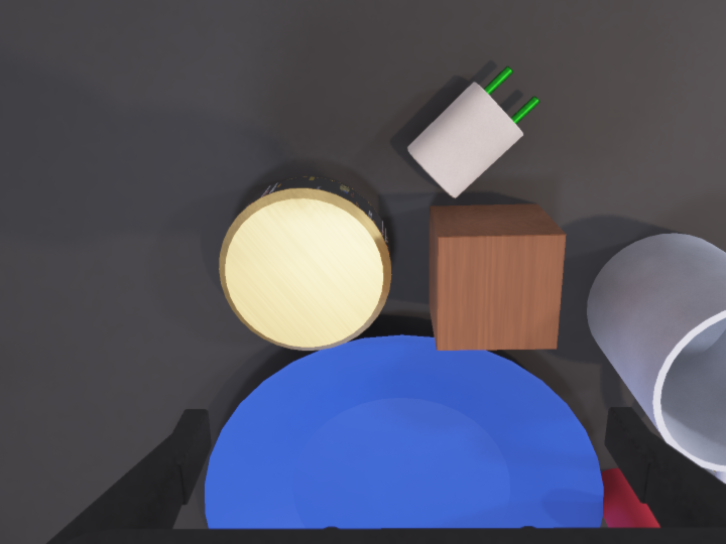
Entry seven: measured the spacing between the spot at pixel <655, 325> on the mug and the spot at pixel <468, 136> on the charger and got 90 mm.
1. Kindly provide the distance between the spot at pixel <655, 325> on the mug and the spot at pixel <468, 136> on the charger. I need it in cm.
9 cm.
